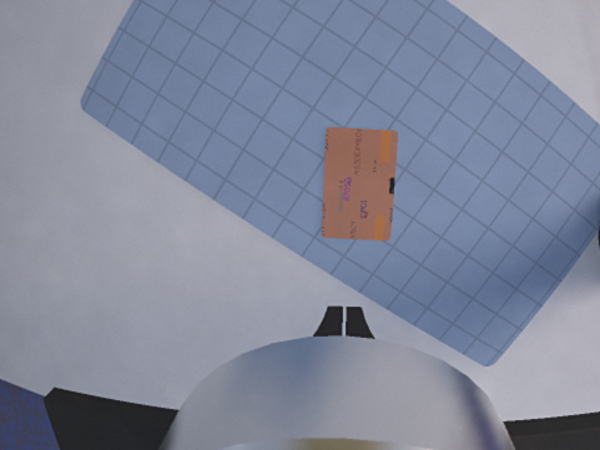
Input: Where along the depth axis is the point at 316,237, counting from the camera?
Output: ~364 mm
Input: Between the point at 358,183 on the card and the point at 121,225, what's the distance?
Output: ~203 mm
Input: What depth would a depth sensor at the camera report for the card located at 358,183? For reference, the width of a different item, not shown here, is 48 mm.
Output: ~348 mm
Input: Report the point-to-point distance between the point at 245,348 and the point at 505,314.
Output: ~229 mm
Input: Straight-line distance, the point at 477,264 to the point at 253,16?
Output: ~263 mm
